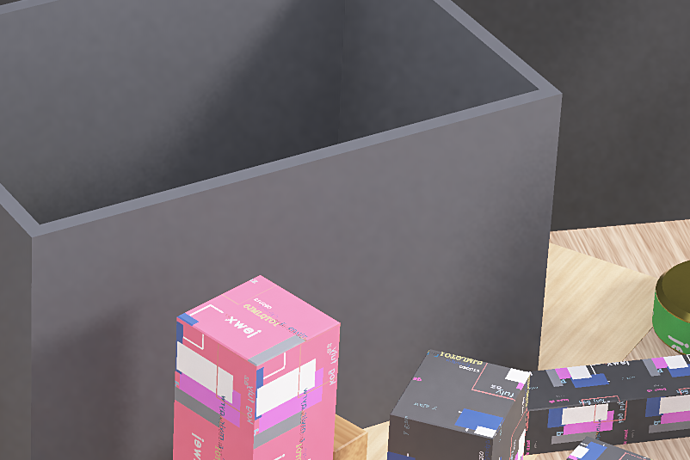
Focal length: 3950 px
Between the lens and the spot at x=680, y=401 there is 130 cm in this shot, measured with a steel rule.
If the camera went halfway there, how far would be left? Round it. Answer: 65 cm
